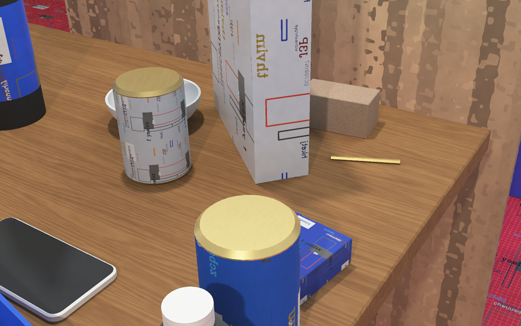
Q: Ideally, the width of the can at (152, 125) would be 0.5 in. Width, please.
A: 2.8 in
